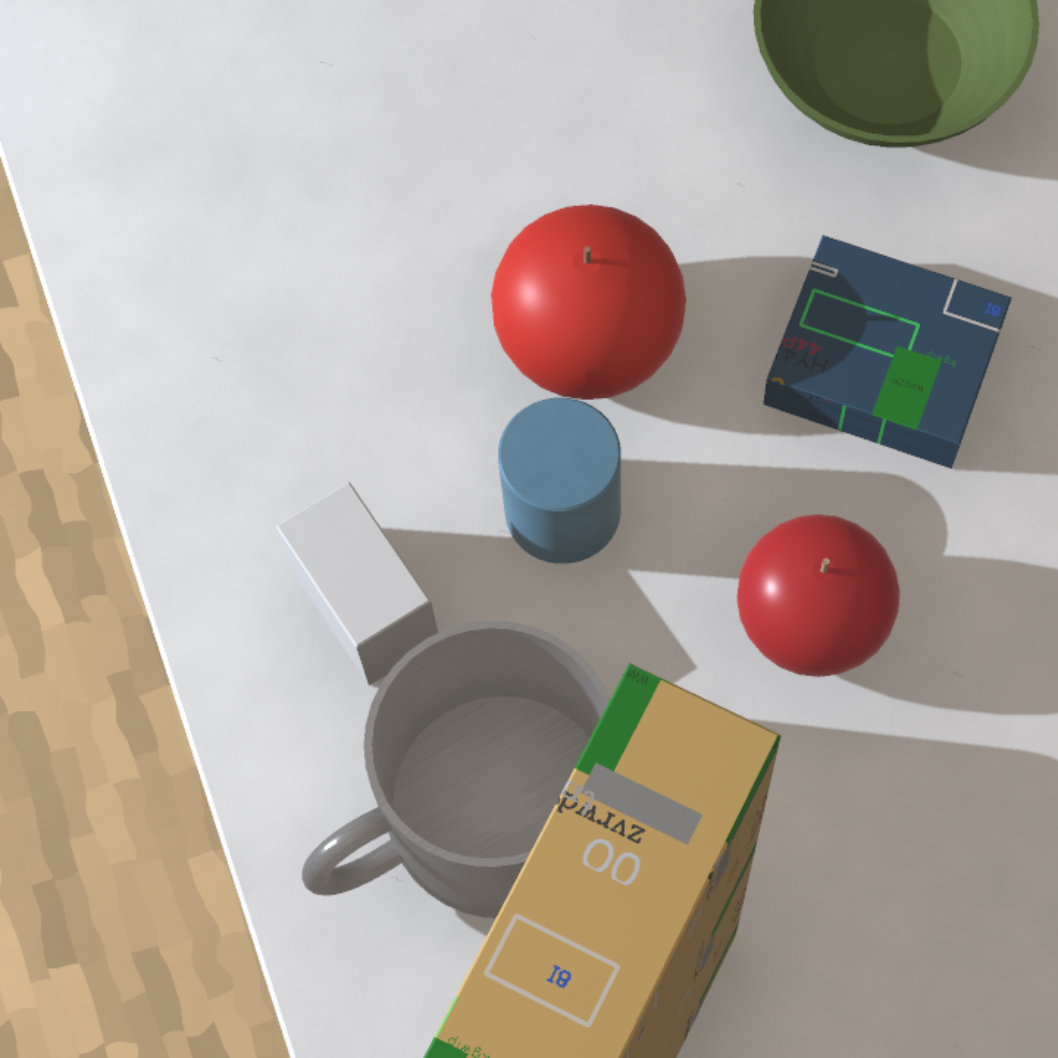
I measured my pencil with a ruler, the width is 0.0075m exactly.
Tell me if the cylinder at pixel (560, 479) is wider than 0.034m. Yep
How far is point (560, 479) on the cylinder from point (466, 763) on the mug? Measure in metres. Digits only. 0.119
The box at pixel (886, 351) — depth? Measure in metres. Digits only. 0.986
